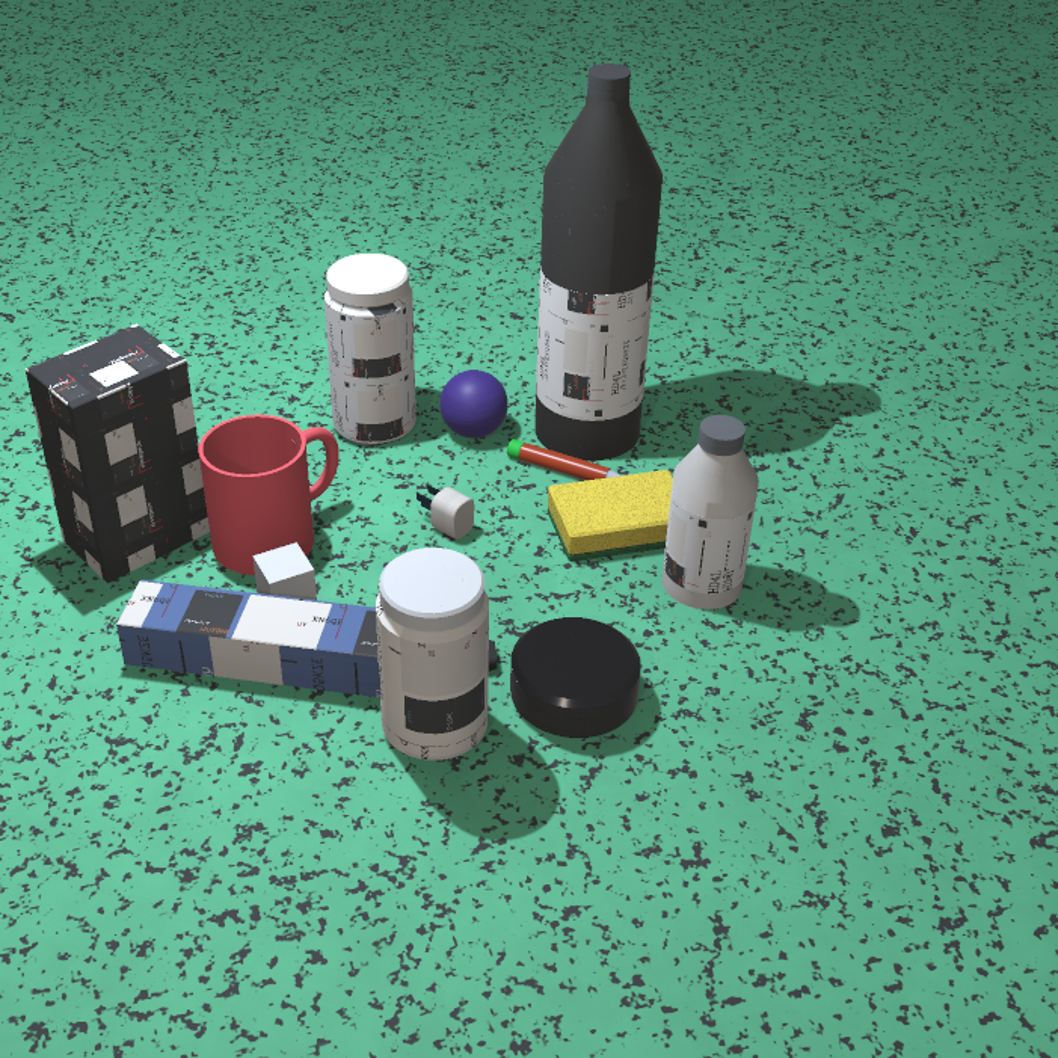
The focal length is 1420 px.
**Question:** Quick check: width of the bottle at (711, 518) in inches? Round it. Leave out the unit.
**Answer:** 2

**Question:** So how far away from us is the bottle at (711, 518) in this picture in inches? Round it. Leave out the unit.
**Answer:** 38

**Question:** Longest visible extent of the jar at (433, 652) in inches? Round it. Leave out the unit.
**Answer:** 5

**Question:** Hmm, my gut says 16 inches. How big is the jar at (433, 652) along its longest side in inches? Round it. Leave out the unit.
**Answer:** 5

